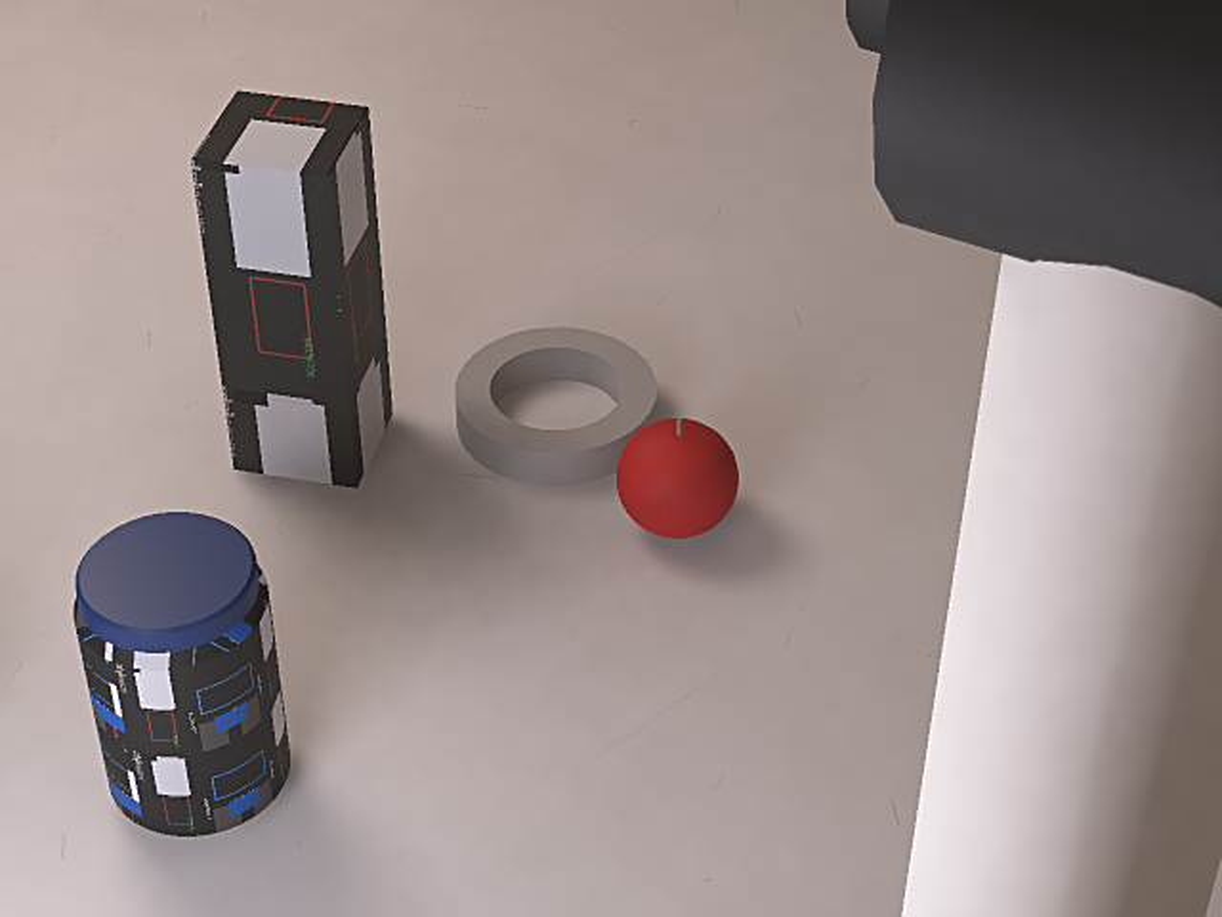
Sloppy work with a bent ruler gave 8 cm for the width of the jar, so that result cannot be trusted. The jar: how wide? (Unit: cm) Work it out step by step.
Distance from the camera ≈ 101.6 cm
Edges: (91, 693), (276, 654)
Size in pixels = √((276 − 91)² + (693 − 654)²) = 189 px
Focal length ≈ 2250 px
Physical size = distance from the camera × size in pixels ÷ focal length = 101.6 × 189 ÷ 2250 = 8.5 cm
